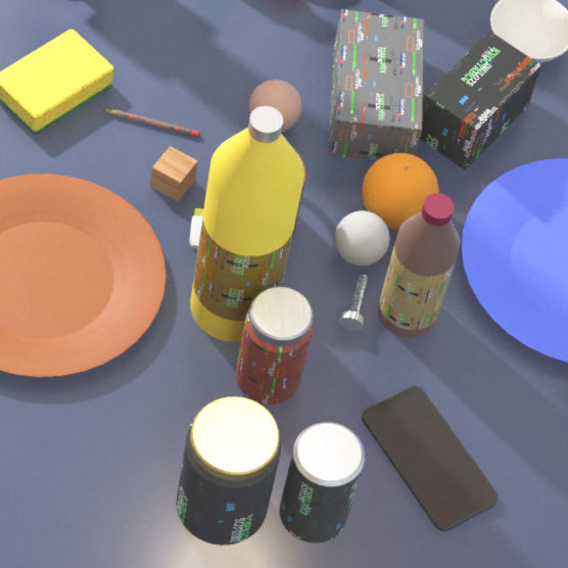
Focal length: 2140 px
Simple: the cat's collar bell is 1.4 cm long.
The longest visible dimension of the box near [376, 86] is 17 cm.
